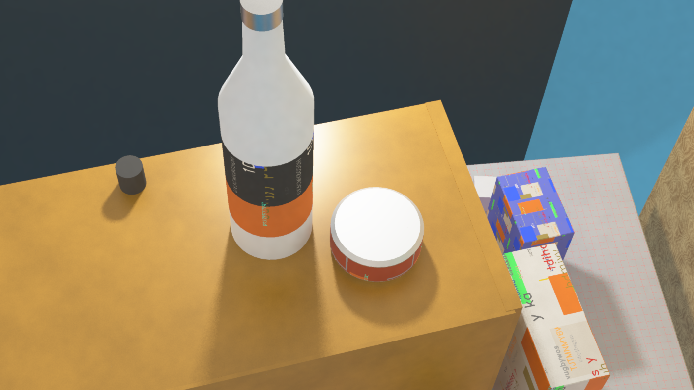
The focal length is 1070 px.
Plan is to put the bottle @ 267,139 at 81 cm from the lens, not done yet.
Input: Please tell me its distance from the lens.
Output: ~82.1 cm
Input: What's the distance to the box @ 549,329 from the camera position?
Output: ~109.2 cm
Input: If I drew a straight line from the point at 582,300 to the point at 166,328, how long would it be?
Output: ~60.5 cm
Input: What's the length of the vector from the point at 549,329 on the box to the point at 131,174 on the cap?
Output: ~44.7 cm
